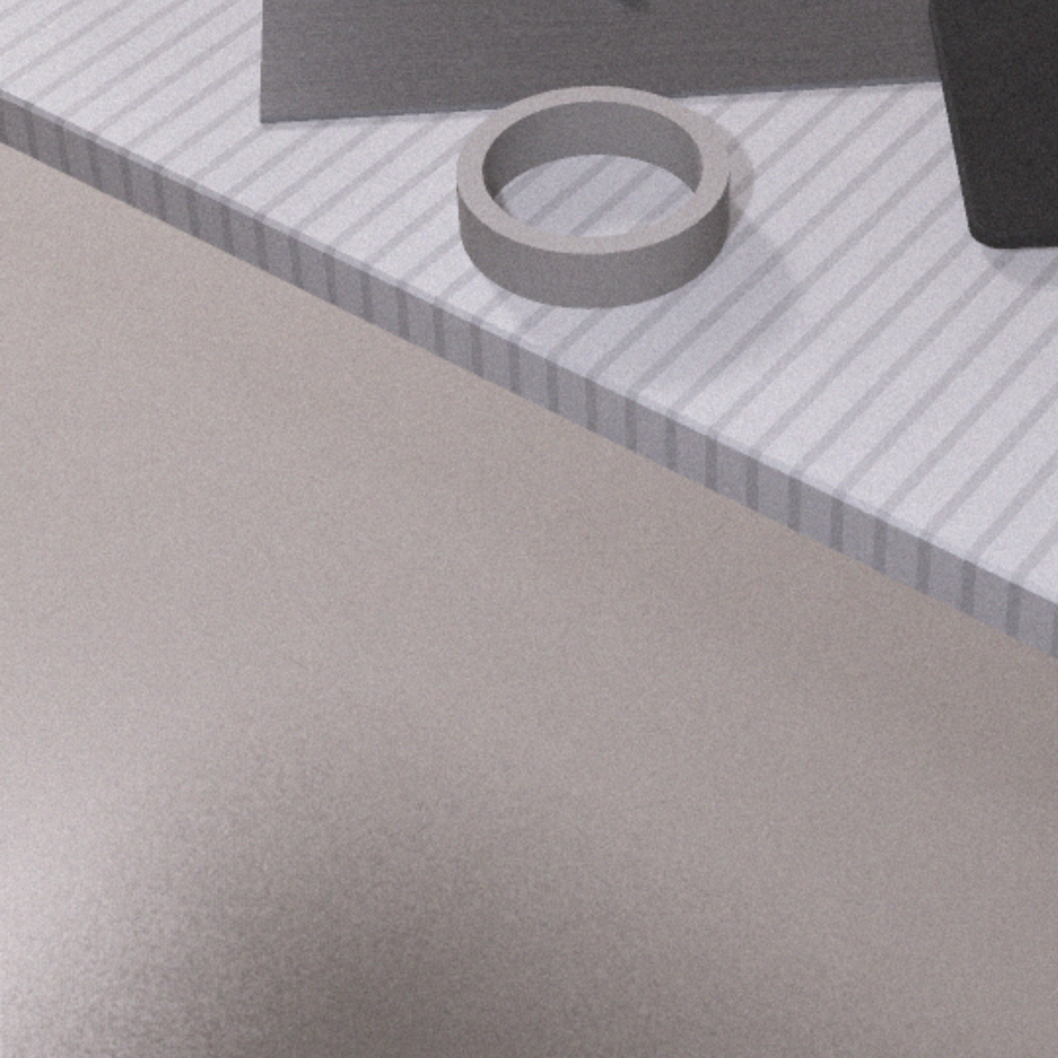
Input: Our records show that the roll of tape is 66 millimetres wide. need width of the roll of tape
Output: 66 millimetres
